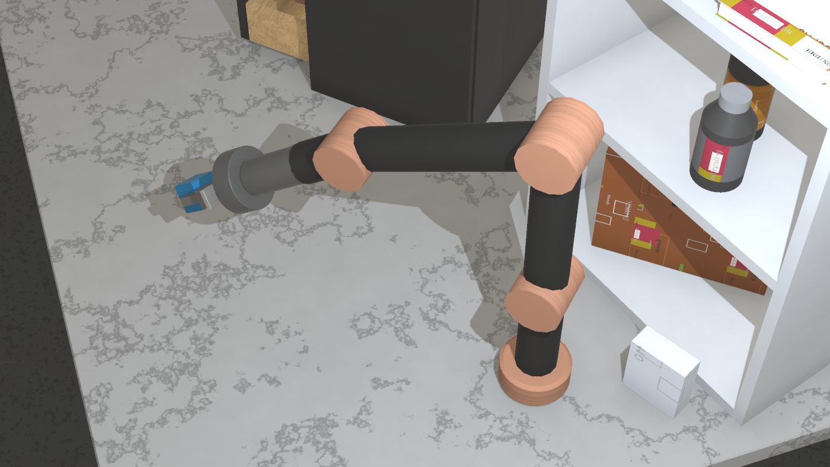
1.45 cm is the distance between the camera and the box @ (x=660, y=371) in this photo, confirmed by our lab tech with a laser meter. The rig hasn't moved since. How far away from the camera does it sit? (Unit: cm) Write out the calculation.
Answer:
1.45 cm can't be right, so I'll go by the picture.
Physical size ~ 7.8 cm
Edges: (629, 351), (691, 392)
Apparent size = sqrt((691 - 629)**2 + (392 - 351)**2) = 74 px
Focal length ~ 1380 px
Depth = focal length * physical size / apparent size = 1380 * 7.8 / 74 = 145.5 cm
